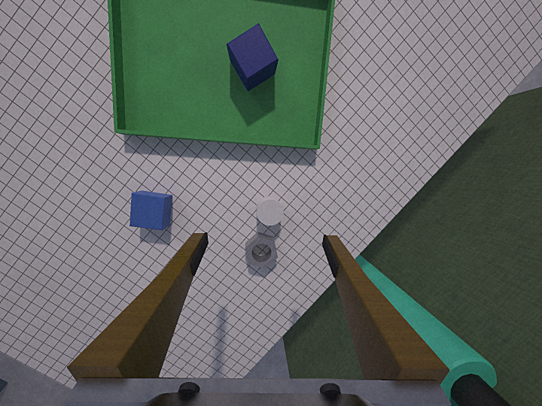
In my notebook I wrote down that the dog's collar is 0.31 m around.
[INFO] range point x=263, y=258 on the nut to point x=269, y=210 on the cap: 0.06 m
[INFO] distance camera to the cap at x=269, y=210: 0.21 m
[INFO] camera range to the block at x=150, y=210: 0.21 m
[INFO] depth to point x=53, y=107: 0.2 m
